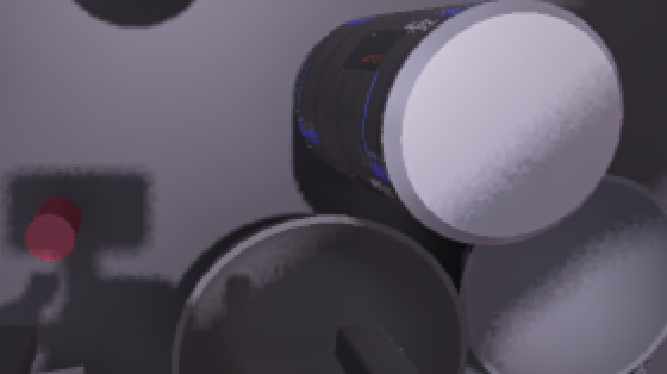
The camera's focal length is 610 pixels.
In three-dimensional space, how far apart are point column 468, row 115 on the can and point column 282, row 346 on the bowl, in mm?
around 168 millimeters

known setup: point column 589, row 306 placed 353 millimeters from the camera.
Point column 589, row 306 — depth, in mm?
353 millimeters

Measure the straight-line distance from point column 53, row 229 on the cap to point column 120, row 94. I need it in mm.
around 69 millimeters

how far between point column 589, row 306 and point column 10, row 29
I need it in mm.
around 313 millimeters

